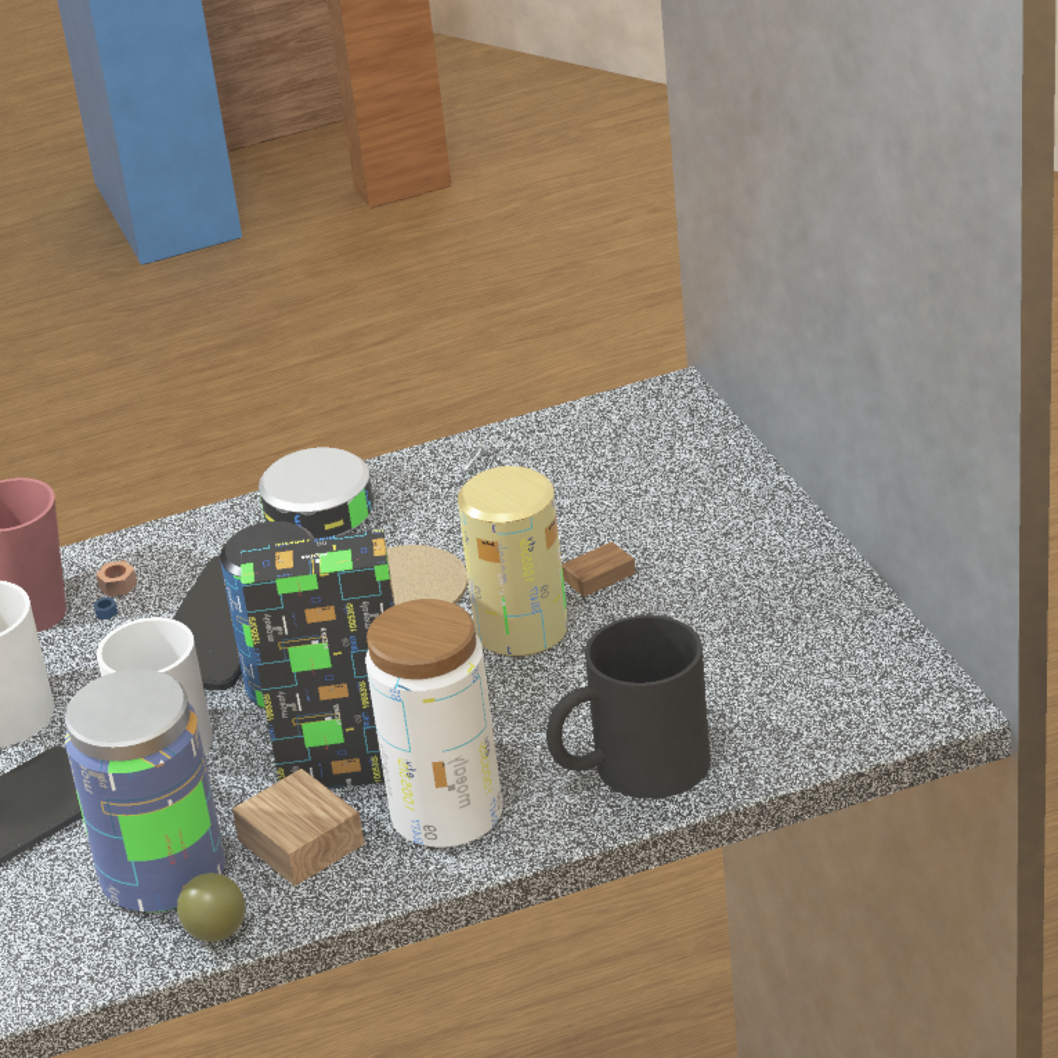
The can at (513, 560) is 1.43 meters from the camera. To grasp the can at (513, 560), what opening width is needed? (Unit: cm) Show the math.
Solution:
Depth: about 143.0 cm (your figure)
Opposite edges: (466, 566), (561, 556)
Size in pixels = sqrt((561 - 466)^2 + (566 - 556)^2) = 96 px
Focal length: about 2720 px
Actual size = depth * size in pixels / focal length = 143.0 * 96 / 2720 = 5.0 cm
